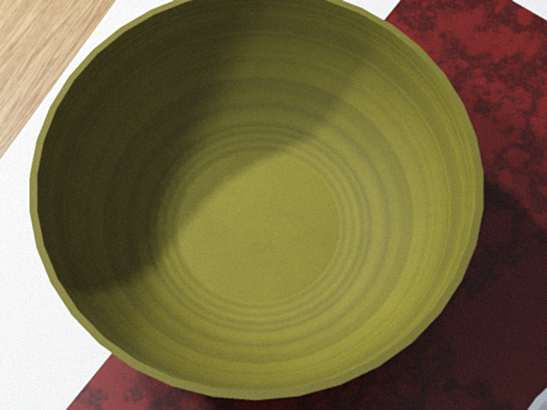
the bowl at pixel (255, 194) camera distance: 441 mm
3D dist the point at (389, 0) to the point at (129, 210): 166 mm
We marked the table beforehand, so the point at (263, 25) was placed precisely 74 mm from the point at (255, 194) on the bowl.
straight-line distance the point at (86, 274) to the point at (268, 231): 83 mm
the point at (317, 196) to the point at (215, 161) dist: 48 mm
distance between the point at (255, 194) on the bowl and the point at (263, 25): 74 mm
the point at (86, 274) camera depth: 399 mm
